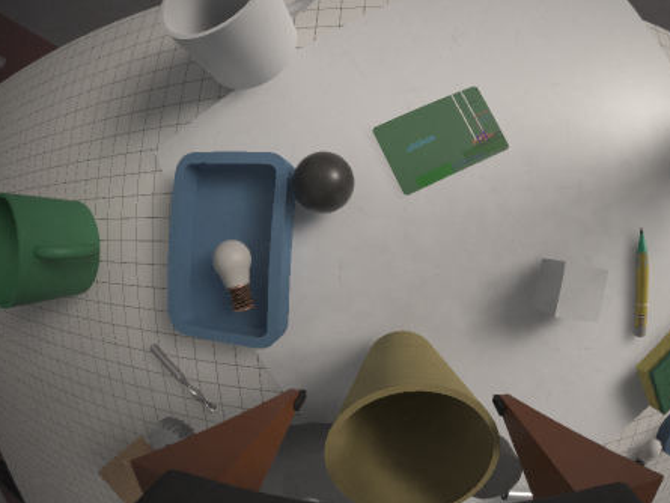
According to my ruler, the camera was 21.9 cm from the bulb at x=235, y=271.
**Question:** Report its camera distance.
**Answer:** 21.9 cm.

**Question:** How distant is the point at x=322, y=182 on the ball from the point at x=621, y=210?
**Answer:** 23.2 cm.

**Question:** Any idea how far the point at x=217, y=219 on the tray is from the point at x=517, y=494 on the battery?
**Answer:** 33.4 cm.

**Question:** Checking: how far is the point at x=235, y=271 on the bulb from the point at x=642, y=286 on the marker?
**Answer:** 30.9 cm.

